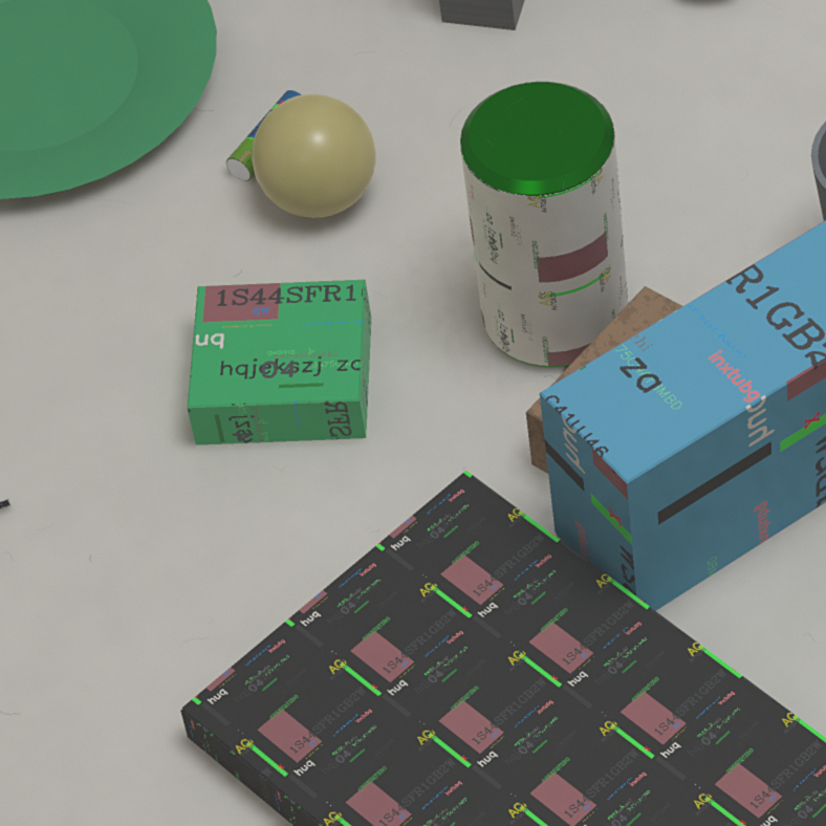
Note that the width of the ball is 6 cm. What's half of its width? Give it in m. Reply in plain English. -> That comes to 0.03 metres.
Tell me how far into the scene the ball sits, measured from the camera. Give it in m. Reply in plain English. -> 1.73 metres.
